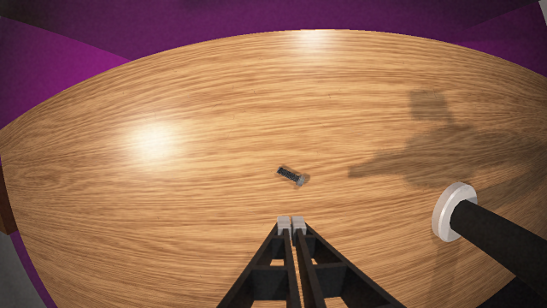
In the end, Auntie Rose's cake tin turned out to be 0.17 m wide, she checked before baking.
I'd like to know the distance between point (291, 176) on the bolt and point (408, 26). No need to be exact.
1.12 m

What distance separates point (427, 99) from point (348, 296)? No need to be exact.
0.25 m

